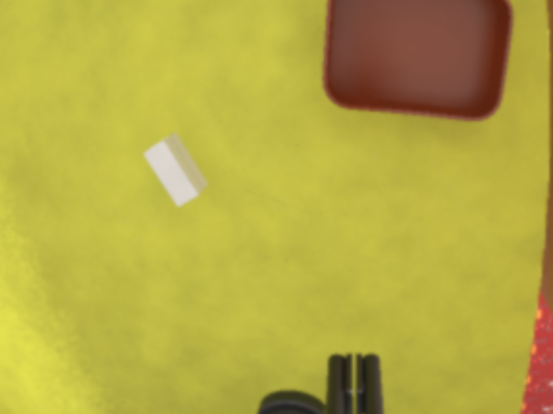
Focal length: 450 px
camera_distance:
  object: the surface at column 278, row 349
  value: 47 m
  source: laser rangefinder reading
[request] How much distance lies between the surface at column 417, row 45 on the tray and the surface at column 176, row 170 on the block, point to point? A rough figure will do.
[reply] approximately 22cm
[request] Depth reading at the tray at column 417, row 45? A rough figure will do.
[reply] approximately 32cm
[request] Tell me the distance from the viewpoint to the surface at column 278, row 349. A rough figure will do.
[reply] That 47 m doesn't fit this picture. I'd estimate 47cm.
